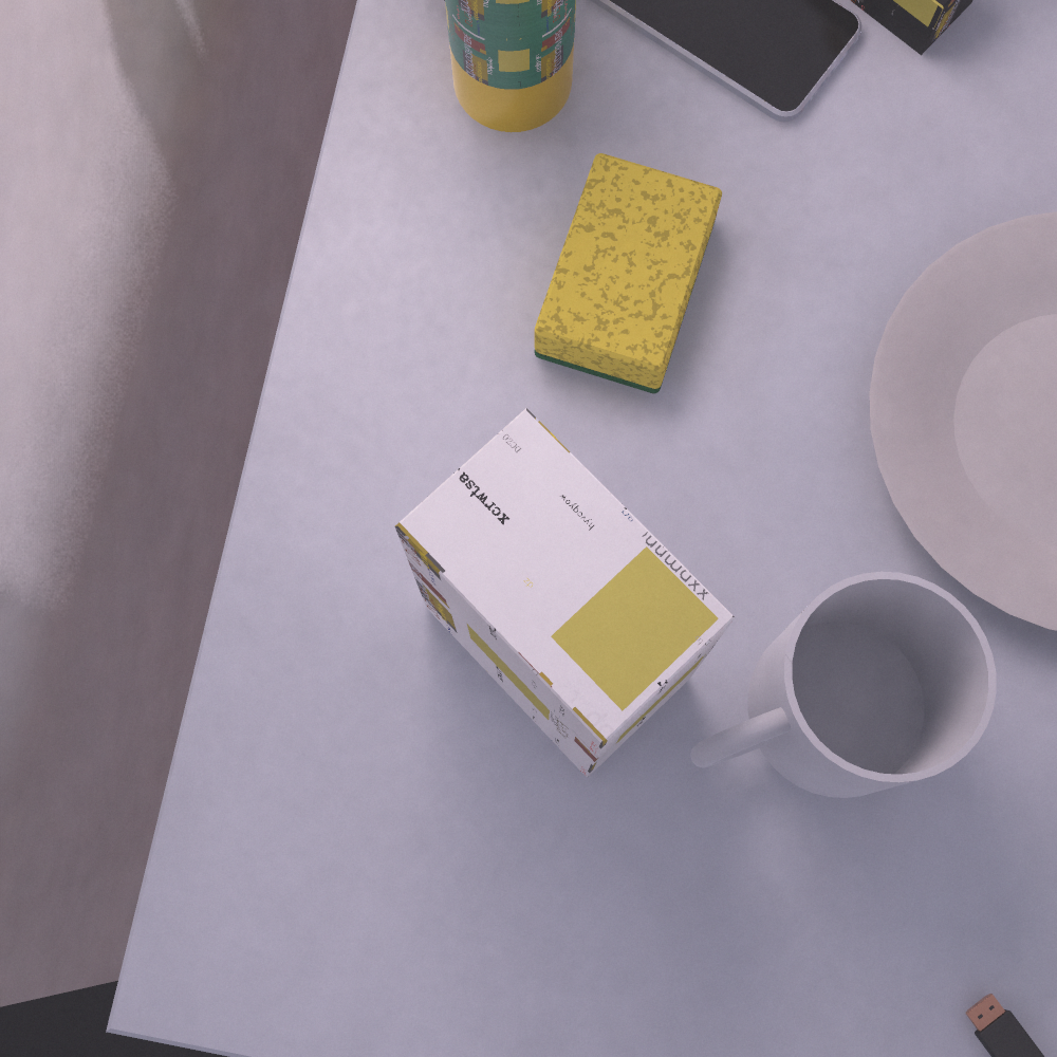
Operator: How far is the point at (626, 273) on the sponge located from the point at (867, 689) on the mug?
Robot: Close to 22 centimetres.
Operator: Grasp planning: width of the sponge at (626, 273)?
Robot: It measures about 6 centimetres.
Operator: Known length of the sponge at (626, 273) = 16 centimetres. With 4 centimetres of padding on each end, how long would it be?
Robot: That comes to 24 centimetres.
